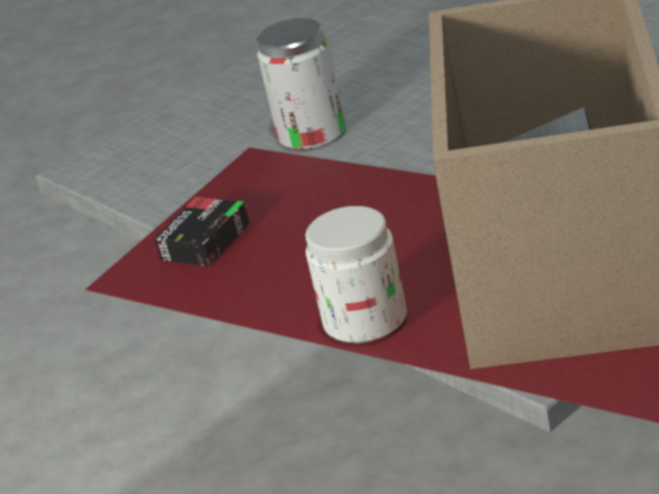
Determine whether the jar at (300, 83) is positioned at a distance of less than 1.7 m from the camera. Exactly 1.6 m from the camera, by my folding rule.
yes

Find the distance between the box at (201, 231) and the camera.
The depth is 1.49 m.

